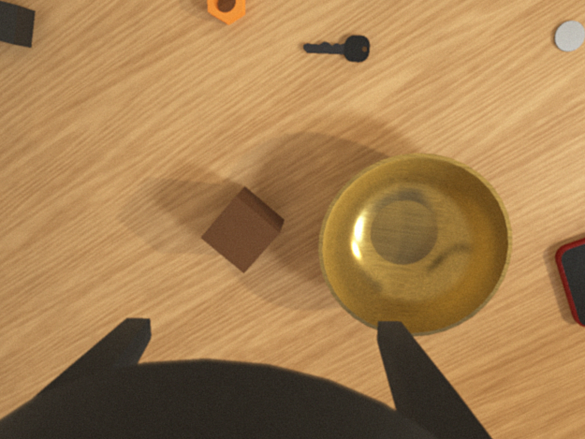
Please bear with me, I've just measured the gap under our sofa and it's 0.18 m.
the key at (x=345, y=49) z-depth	0.36 m
